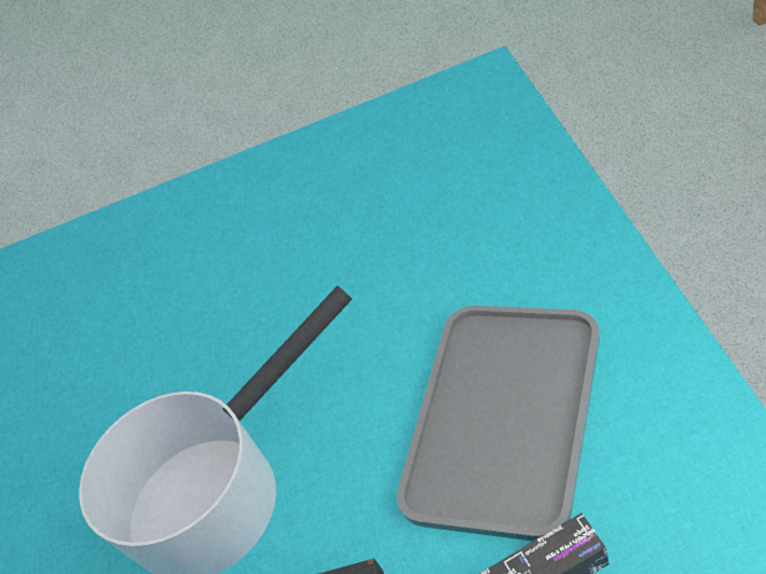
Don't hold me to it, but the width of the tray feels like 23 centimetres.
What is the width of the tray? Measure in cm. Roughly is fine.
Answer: 18
